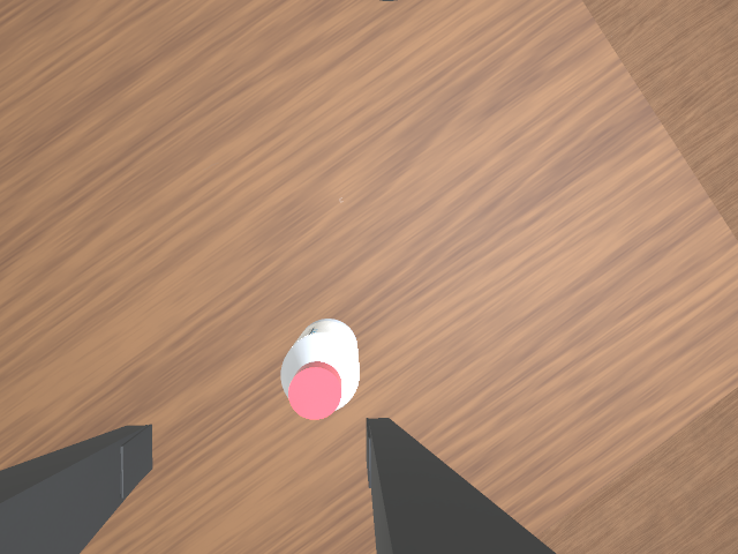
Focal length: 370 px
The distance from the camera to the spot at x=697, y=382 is 342 mm.
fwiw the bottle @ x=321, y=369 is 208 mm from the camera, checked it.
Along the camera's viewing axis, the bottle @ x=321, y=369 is 208 mm out.
